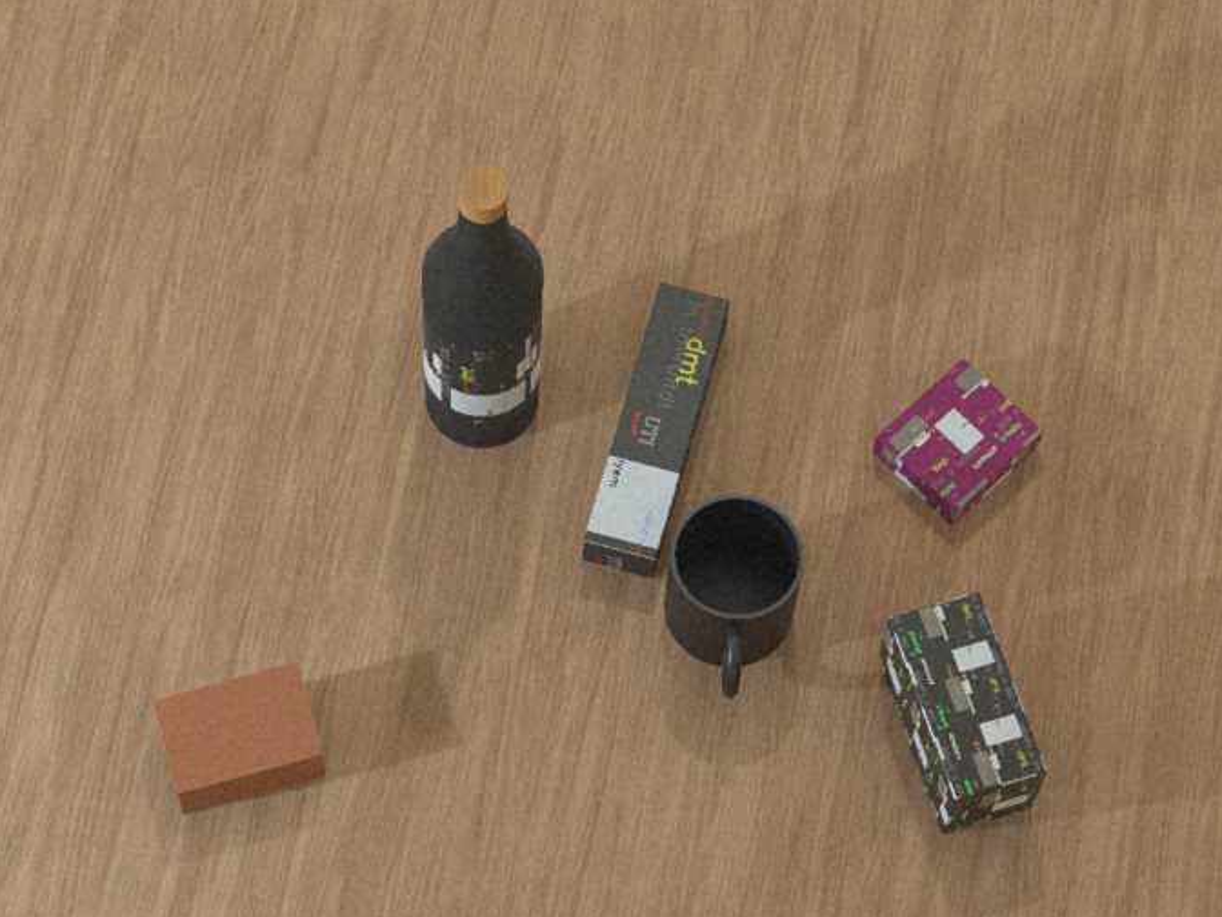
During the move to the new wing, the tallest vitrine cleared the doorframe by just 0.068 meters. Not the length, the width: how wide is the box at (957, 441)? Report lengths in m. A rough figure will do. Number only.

0.1

